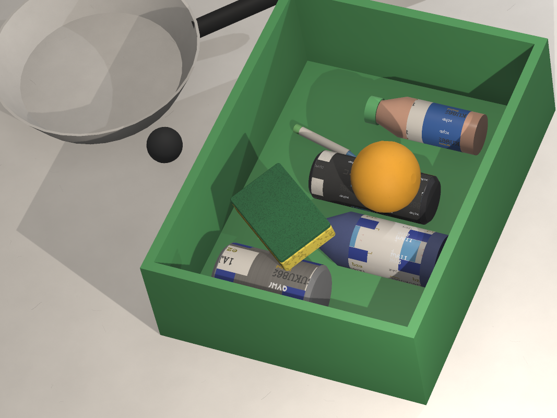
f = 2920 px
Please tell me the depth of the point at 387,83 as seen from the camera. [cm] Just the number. 323
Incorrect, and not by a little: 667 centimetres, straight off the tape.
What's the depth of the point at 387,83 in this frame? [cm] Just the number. 667
